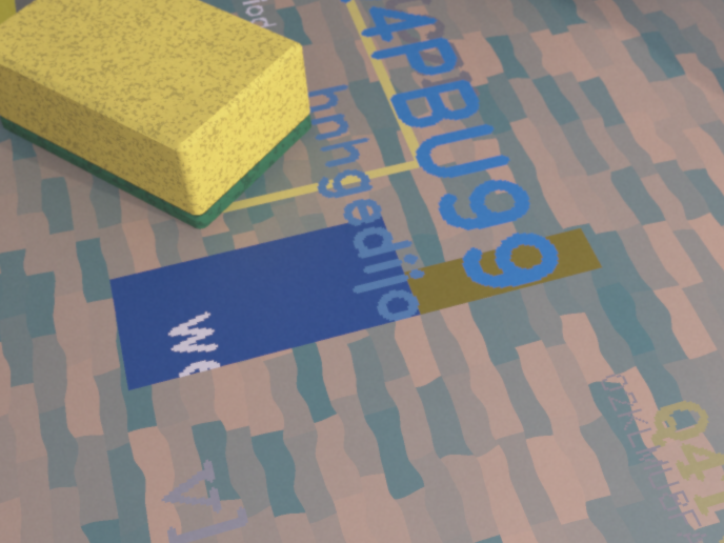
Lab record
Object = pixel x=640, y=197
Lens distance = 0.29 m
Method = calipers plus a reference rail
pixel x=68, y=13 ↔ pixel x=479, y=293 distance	0.131 m
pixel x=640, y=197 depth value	0.29 m
